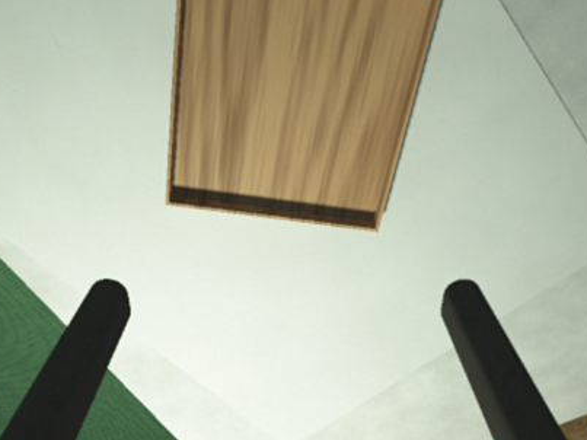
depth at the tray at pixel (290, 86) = 28.6 cm.
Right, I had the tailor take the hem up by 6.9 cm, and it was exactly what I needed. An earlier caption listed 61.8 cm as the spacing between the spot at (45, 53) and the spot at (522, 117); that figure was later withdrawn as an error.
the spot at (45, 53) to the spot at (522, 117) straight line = 28.3 cm.
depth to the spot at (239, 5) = 26.4 cm.
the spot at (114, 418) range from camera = 155.1 cm.
